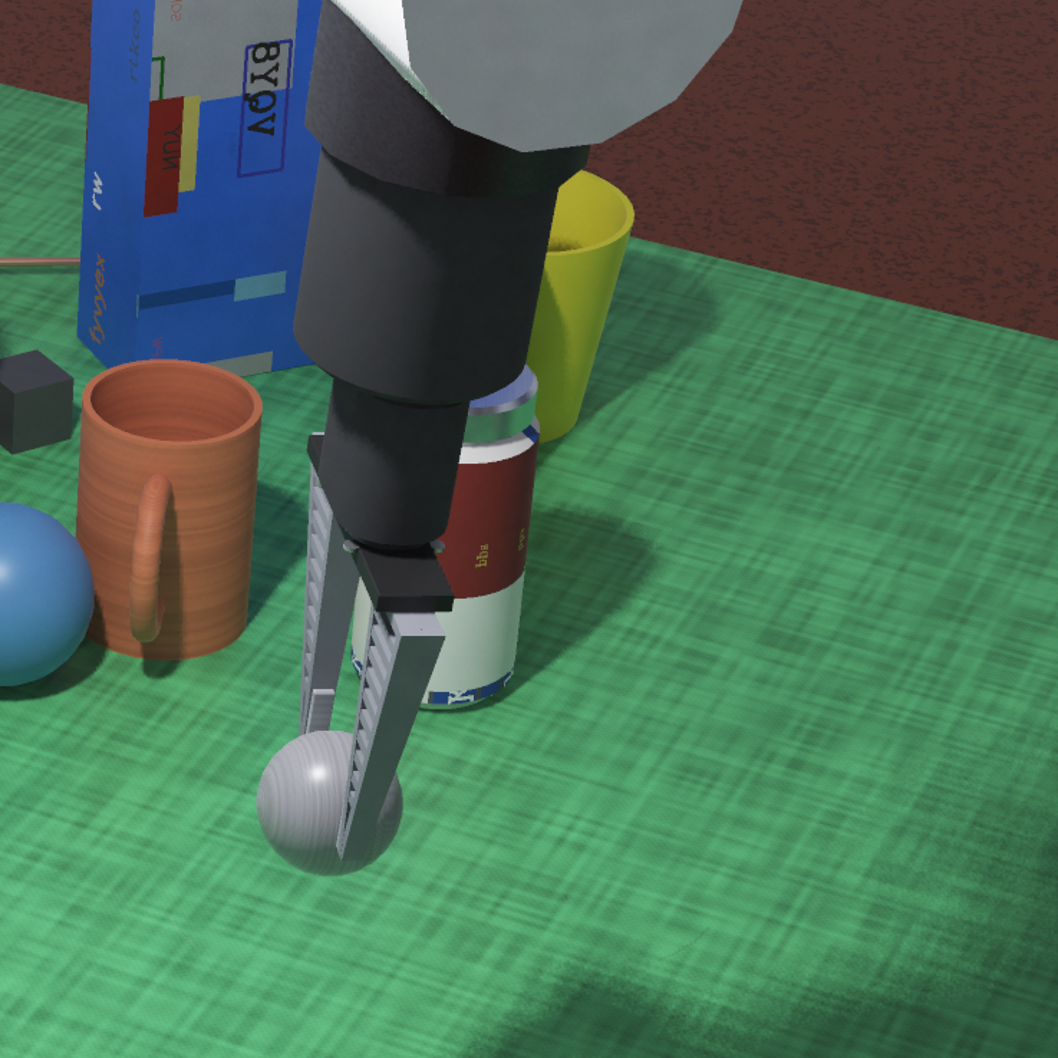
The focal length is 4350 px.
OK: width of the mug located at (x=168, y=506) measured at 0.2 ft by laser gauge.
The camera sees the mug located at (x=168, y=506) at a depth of 4.9 ft.
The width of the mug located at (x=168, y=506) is 0.2 ft.
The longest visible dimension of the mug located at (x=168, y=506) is 0.3 ft.
